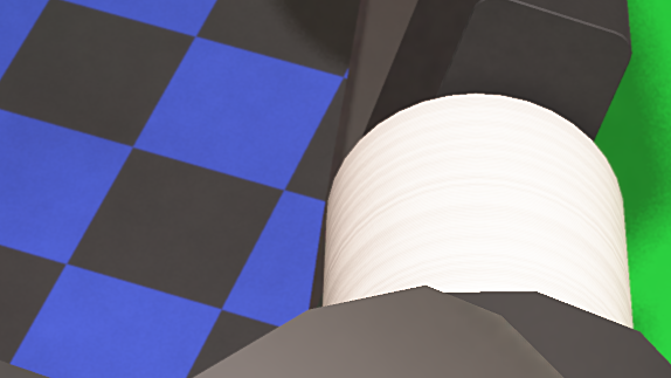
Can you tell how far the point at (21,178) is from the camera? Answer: Maybe 34 in.
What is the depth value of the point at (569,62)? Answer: Its depth is about 23 in.
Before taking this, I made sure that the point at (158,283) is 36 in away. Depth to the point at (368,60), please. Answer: Depth: 32 in.
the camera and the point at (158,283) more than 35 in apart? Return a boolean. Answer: True
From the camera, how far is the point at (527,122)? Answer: It's 25 in away.
